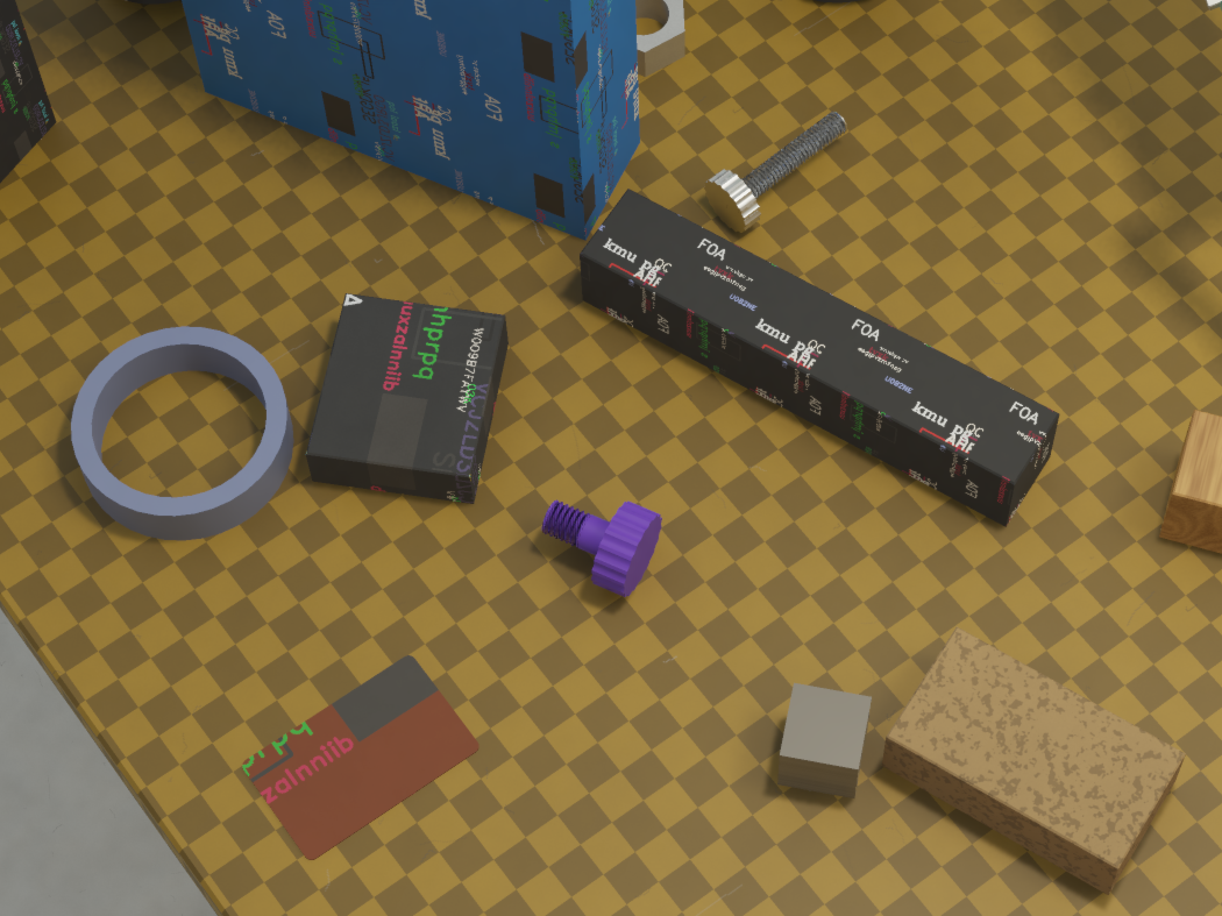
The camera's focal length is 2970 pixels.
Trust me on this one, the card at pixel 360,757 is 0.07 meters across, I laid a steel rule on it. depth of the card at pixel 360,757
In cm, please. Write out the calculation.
Physical span ≈ 7.0 cm (your figure)
Edges: (327, 706), (394, 806)
Span in the image = sqrt((394 - 327)^2 + (806 - 706)^2) = 120 px
Distance from the camera = focal length * physical span / span in the image = 2970 * 7.0 / 120 = 173.2 cm
